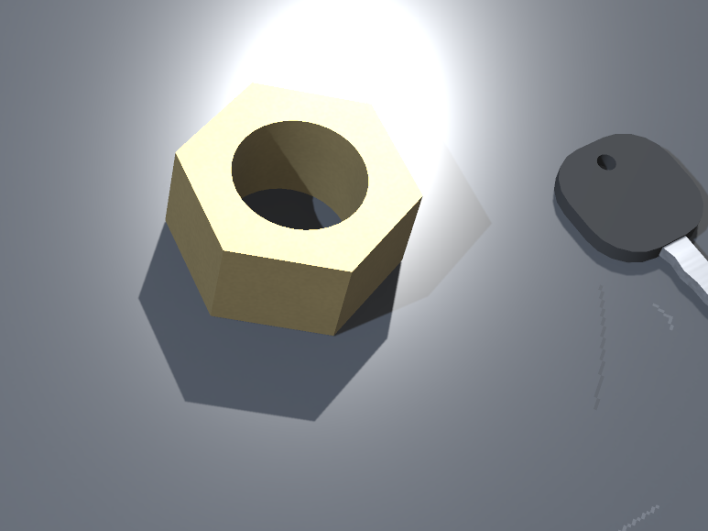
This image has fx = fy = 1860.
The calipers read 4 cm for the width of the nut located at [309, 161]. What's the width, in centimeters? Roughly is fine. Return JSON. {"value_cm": 4}
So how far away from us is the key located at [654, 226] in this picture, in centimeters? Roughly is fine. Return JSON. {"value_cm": 33}
